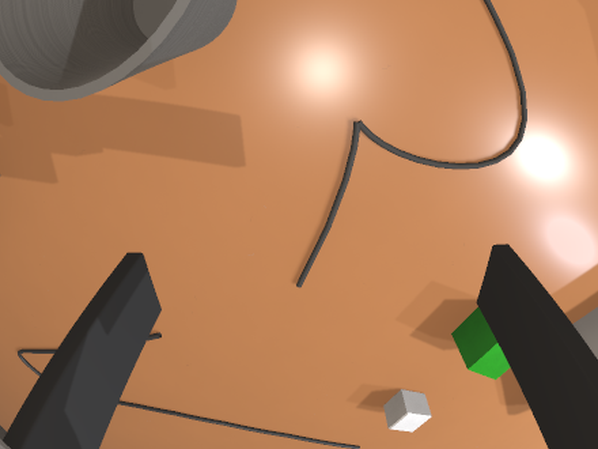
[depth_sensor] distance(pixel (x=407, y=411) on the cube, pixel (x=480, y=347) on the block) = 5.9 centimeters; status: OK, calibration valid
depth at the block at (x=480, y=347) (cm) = 13.7
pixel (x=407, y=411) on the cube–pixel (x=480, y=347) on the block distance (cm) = 5.9
